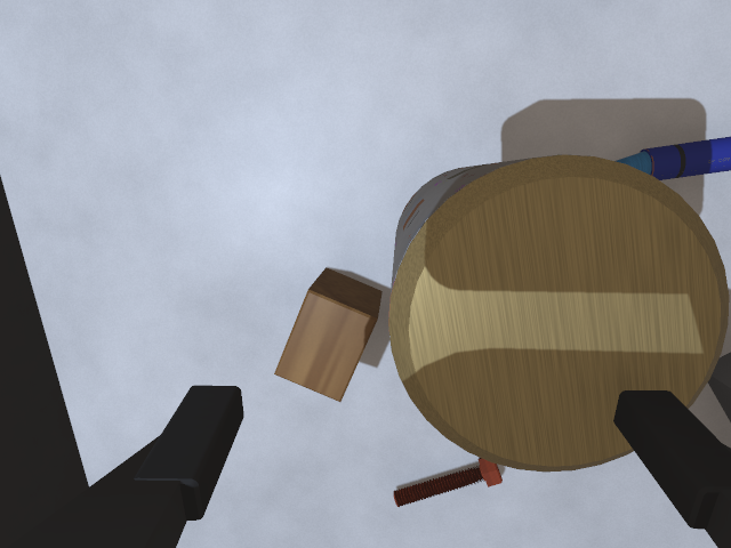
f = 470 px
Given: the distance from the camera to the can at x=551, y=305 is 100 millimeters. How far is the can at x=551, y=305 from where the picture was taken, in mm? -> 100 millimeters
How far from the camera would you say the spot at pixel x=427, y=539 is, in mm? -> 271 millimeters
